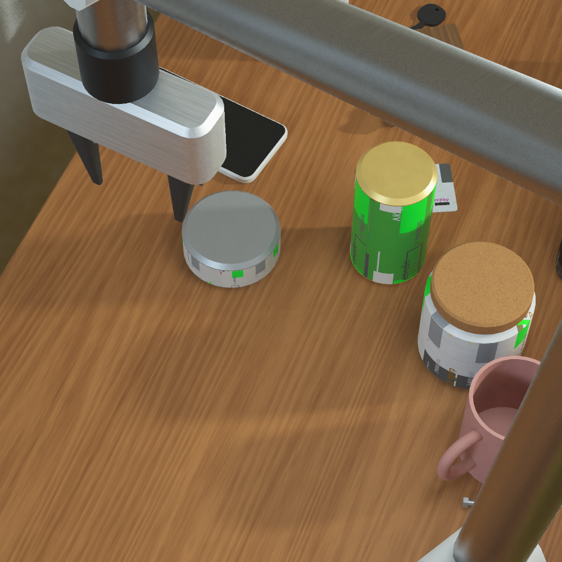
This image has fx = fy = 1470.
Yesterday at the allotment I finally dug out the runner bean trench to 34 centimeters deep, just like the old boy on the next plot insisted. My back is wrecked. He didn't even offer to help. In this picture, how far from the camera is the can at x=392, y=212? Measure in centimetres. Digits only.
117.8
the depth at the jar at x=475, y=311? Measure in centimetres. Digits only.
113.8
